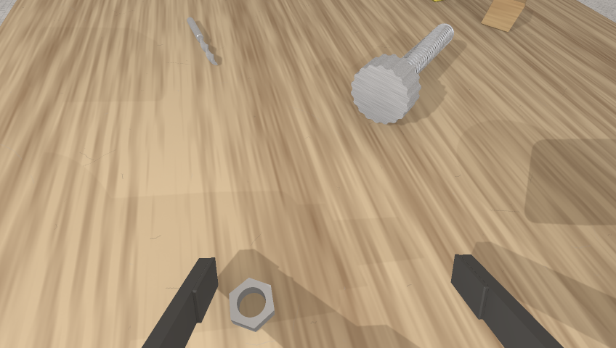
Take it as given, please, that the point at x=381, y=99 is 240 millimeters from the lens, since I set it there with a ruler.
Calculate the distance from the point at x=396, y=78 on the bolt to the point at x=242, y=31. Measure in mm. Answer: 204 millimeters
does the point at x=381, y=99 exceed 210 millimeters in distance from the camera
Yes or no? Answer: yes
